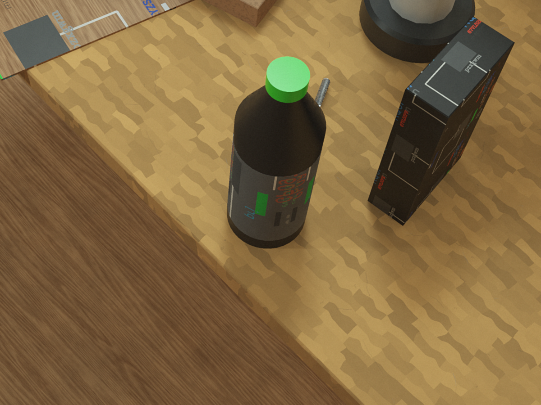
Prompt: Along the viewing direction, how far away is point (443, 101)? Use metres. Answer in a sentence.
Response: The z-distance from the camera to point (443, 101) is 0.712 m.

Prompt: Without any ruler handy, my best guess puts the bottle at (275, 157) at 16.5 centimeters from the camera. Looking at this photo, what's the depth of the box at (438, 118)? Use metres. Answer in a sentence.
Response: The box at (438, 118) has a depth from the camera of 0.714 m.

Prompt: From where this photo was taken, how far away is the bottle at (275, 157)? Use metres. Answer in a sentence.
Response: The scene depth at the bottle at (275, 157) is 0.707 m.

